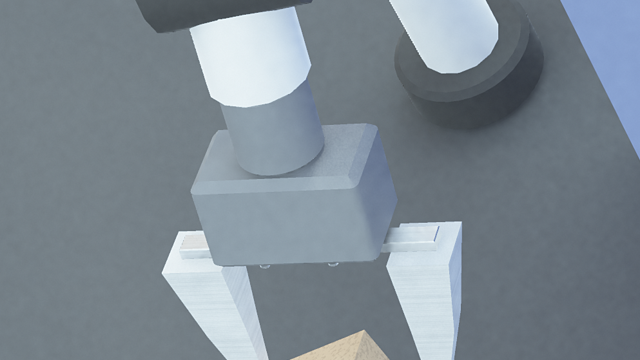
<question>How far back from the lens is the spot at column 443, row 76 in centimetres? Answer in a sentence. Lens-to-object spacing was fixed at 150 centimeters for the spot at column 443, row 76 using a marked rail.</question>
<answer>Along the camera's viewing axis, the spot at column 443, row 76 is 150 centimeters out.</answer>
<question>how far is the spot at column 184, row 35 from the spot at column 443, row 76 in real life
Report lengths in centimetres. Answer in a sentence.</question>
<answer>A straight line from the spot at column 443, row 76 to the spot at column 184, row 35 would be 17 centimeters long.</answer>
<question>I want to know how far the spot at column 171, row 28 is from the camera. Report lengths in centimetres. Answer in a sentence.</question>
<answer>Seen from the camera, the spot at column 171, row 28 lies at a depth of 115 centimeters.</answer>
